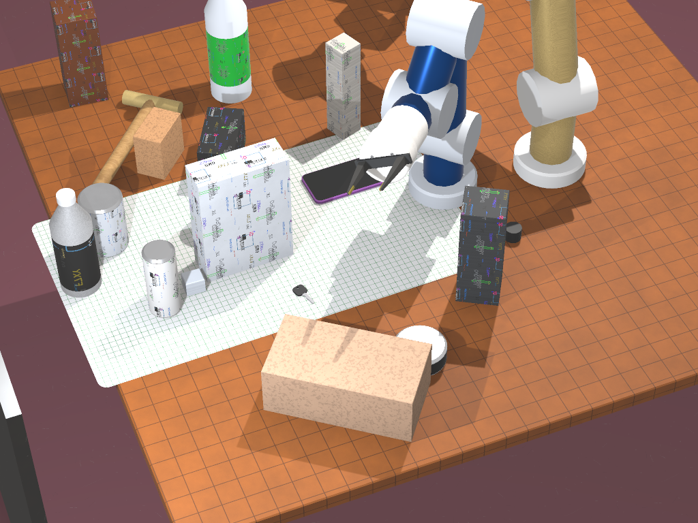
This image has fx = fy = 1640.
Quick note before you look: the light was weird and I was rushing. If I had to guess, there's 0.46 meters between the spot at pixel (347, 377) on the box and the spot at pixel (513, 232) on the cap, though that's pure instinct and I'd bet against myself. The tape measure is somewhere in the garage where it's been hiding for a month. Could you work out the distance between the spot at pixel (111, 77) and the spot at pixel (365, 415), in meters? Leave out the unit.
0.97
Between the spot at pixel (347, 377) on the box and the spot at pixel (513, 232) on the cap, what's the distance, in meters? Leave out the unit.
0.47
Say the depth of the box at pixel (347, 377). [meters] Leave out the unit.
2.46
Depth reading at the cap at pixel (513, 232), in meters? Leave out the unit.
2.76
